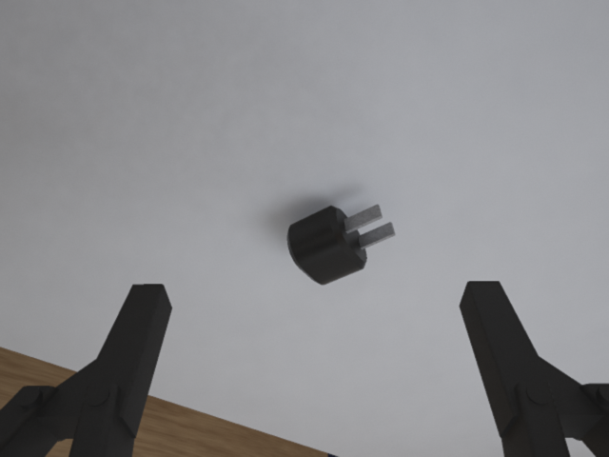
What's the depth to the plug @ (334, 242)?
0.165 m
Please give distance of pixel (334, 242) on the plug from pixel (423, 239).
0.057 m
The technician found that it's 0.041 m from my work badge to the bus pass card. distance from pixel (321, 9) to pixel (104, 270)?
0.147 m
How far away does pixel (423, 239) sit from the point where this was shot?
0.202 m
